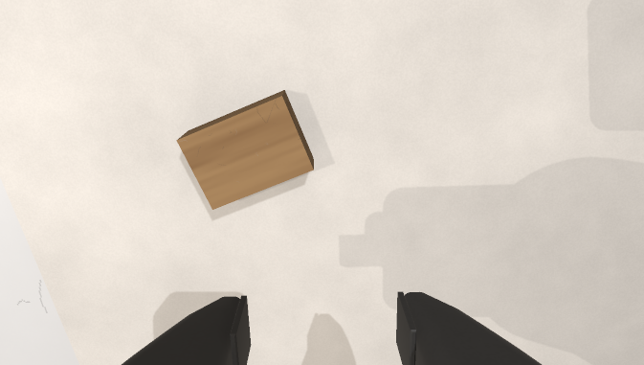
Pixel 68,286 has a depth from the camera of 0.216 metres.
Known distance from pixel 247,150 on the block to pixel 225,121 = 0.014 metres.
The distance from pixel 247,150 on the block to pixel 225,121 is 0.014 metres.
